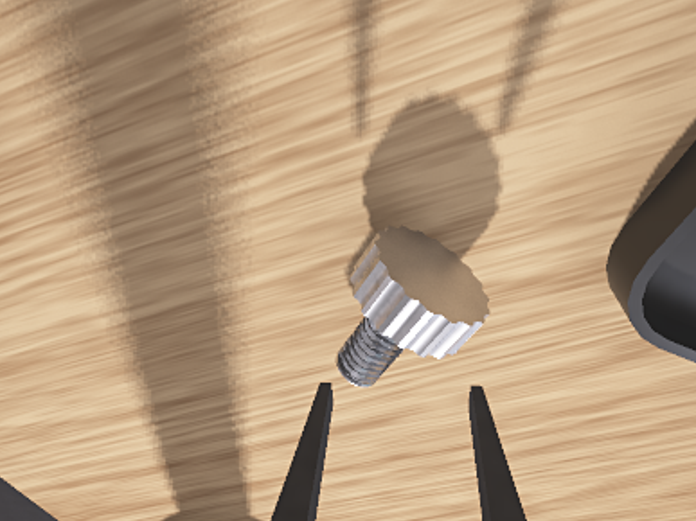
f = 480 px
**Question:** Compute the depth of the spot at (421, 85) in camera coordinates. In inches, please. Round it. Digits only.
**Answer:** 6

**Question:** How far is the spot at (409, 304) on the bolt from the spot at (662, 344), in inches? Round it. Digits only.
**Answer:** 4

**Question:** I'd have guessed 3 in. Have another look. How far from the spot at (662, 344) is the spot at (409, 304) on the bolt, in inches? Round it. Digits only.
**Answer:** 4

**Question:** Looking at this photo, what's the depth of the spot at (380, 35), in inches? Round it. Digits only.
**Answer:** 6

